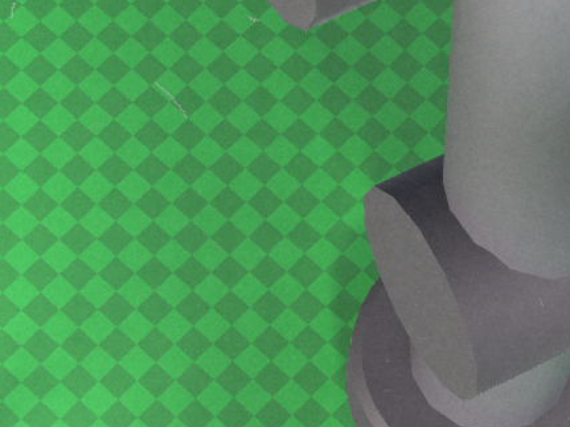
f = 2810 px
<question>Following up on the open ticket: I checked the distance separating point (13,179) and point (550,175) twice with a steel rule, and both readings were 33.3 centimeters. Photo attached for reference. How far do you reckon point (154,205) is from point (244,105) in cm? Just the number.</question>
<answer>6.1</answer>
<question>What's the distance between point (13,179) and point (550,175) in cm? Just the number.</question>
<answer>33.3</answer>
